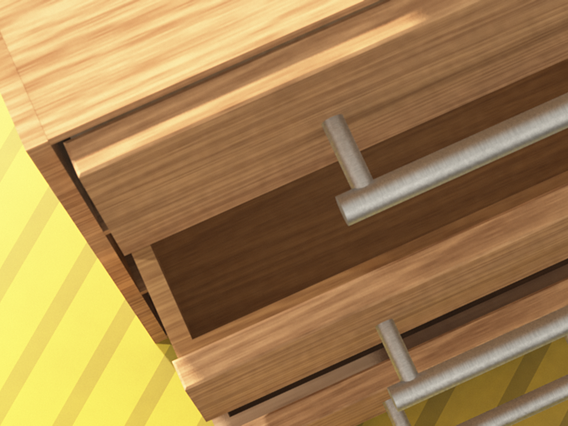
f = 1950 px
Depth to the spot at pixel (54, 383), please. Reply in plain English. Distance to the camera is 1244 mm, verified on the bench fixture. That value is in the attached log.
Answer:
Based on your figure, 1244 mm.
